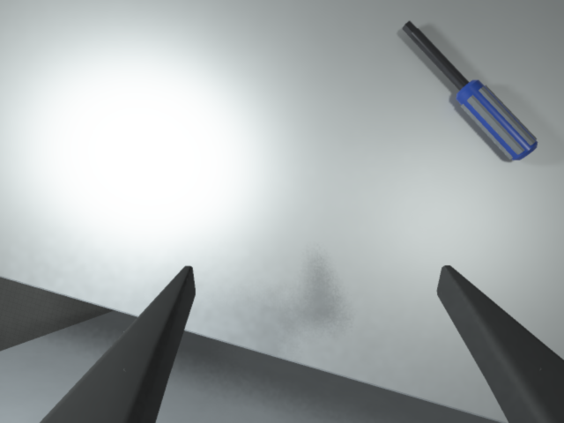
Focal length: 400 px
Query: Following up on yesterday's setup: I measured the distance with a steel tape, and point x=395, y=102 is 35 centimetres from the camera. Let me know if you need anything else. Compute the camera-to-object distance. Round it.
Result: 35 centimetres
